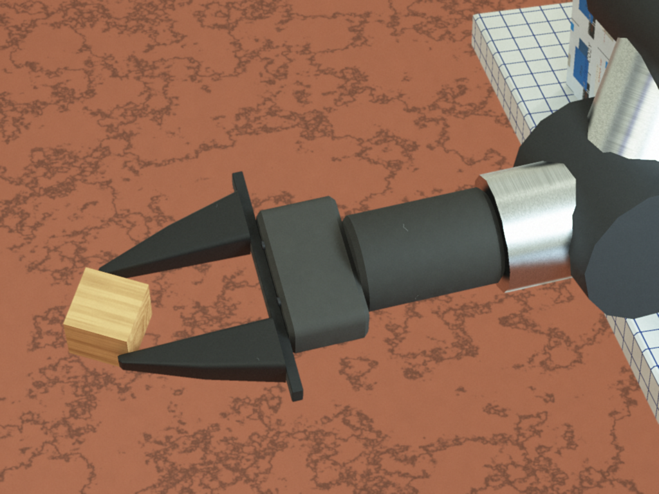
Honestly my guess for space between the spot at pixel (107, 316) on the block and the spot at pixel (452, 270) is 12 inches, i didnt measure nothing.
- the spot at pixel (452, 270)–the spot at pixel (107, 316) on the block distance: 7 inches
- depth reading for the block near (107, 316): 42 inches
